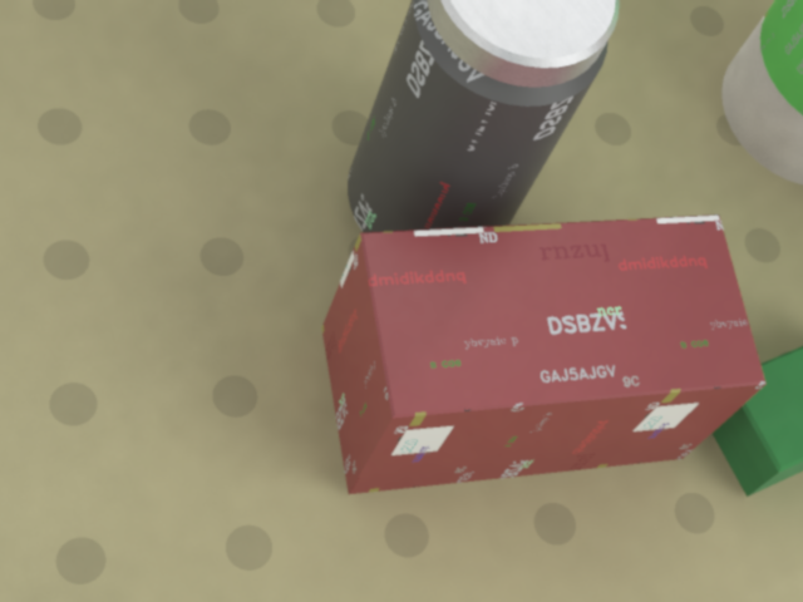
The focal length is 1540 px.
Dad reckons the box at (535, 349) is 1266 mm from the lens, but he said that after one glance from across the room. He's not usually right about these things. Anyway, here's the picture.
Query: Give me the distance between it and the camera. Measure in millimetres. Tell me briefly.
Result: Close to 499 mm.
